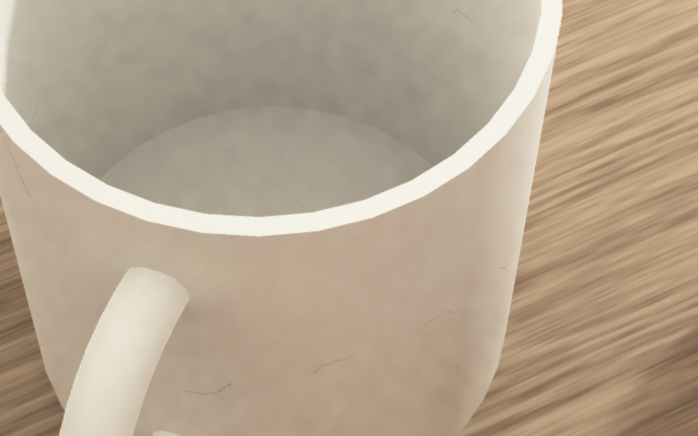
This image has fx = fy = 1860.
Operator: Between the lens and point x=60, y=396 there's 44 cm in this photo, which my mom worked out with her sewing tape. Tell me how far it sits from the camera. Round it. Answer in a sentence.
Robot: The distance from the camera to point x=60, y=396 is 44 cm.
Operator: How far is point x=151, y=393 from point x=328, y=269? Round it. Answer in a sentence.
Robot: Between point x=151, y=393 and point x=328, y=269, the distance is 7 cm.
